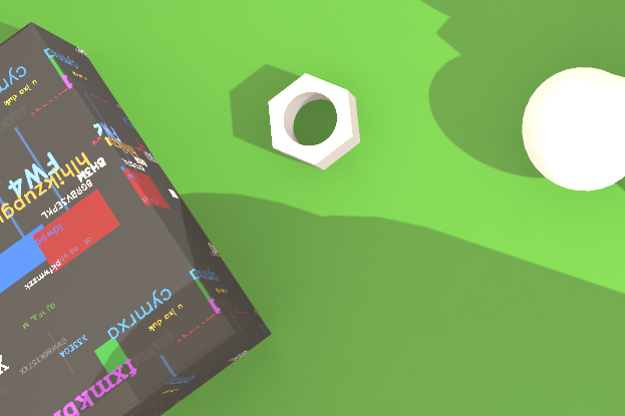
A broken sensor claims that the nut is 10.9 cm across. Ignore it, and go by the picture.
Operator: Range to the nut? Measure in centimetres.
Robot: approx. 26.9 cm
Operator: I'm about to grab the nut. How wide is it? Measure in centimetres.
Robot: approx. 1.9 cm
